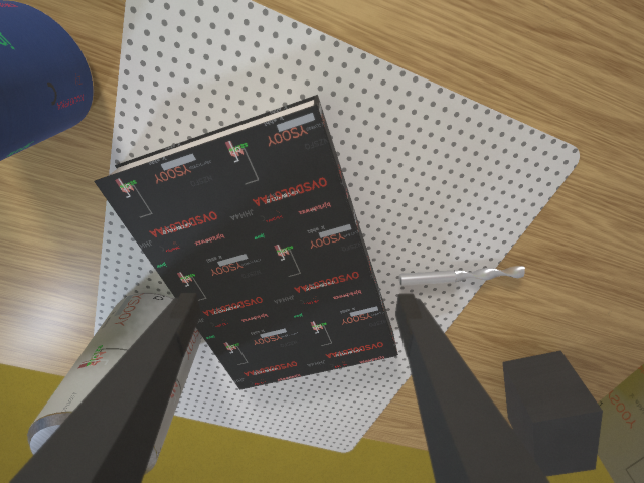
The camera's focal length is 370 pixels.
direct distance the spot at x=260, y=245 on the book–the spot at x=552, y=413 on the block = 261 millimetres.
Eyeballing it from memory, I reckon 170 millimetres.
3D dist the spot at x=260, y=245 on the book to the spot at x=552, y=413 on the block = 261 millimetres.
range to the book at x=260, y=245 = 241 millimetres.
